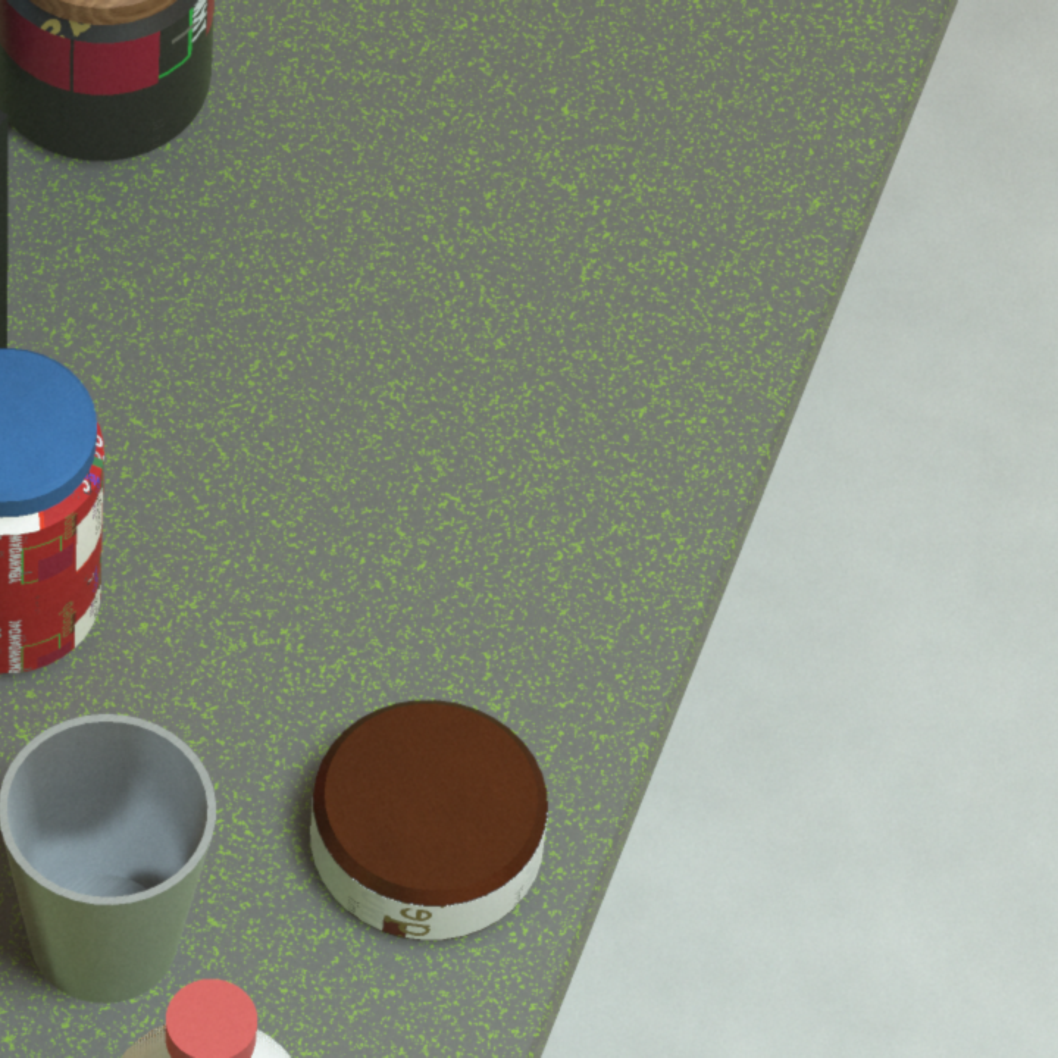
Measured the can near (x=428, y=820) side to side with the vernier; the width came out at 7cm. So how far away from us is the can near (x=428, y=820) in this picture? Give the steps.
Actual size = 7.0 cm (your figure)
Opposite edges: (311, 804), (544, 836)
Size in pixels = sqrt((544 - 311)^2 + (836 - 804)^2) = 235 px
Focal length ≈ 7270 px
Distance = focal length * actual size / size in pixels = 7270 * 7.0 / 235 = 216.6 cm
